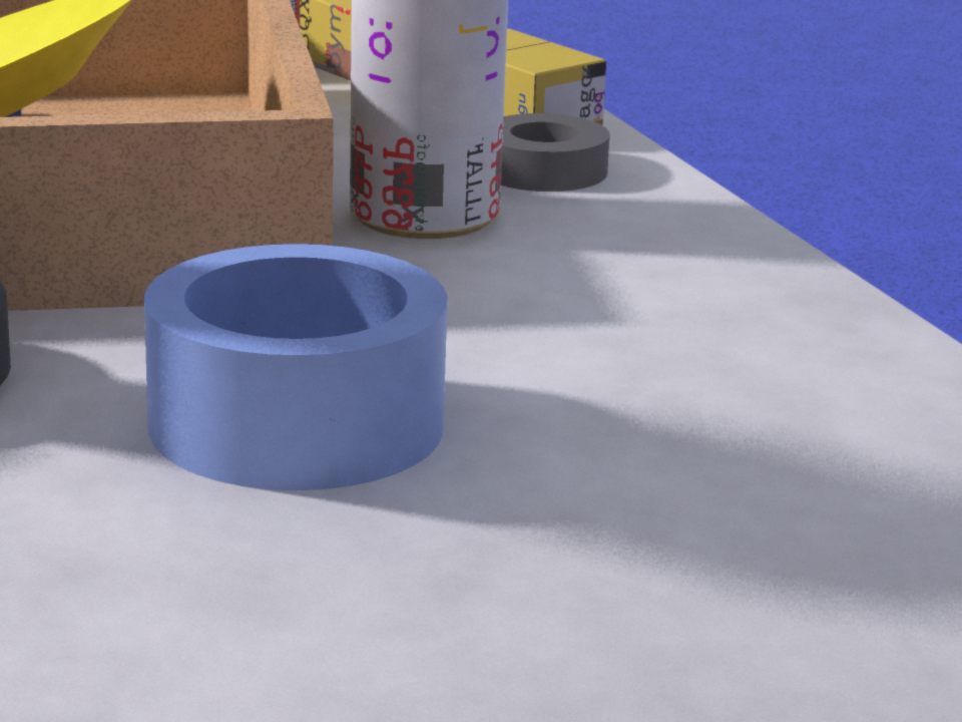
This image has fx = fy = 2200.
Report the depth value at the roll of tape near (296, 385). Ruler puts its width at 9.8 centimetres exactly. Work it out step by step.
Real span = 9.8 cm (from the question)
Edges: (146, 367), (444, 367)
Span in pixels = 444 - 146 = 298 px
Distance from the camera = focal length * real span / span in pixels = 2200 * 9.8 / 298 = 72.3 cm
